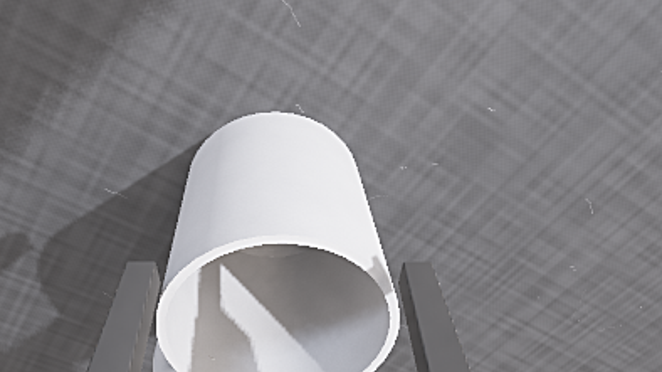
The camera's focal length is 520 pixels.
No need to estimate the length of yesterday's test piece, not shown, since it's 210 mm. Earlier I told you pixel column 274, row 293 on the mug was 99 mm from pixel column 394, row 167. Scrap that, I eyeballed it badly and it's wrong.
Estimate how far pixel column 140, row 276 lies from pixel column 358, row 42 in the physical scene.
about 120 mm
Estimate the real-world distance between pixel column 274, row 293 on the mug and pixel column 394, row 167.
about 77 mm
